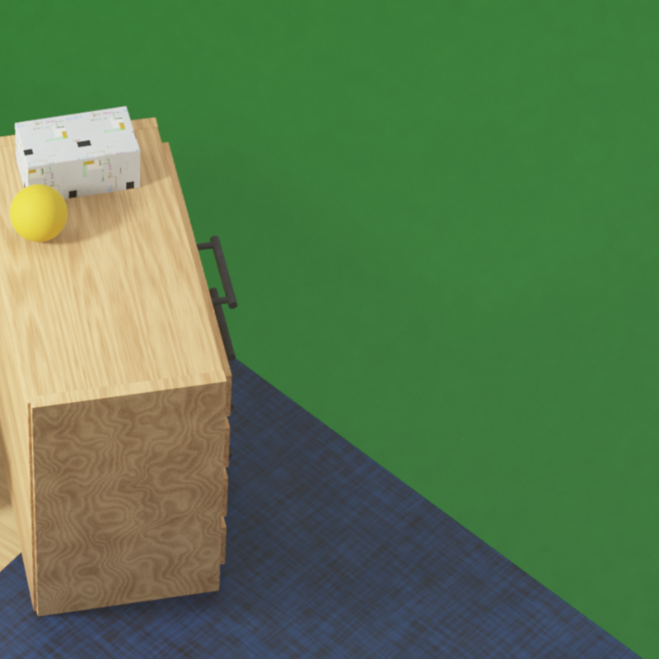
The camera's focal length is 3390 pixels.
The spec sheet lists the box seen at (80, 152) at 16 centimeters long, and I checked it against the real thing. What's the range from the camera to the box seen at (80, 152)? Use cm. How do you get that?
Physical size ≈ 16.0 cm (your figure)
Endpoints: (17, 164), (138, 146)
Size in the image = sqrt((138 - 17)^2 + (164 - 146)^2) = 122 px
Distance from the camera = focal length * physical size / size in the image = 3390 * 16.0 / 122 = 444.6 cm
